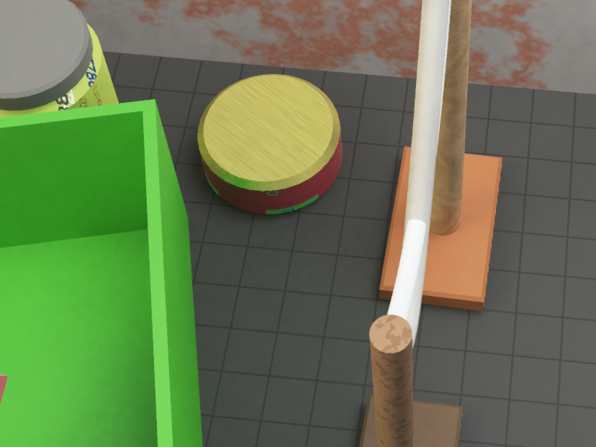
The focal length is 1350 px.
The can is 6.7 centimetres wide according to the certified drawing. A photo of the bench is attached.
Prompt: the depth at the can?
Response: 64.6 centimetres.

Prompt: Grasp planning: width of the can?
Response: 6.7 centimetres.

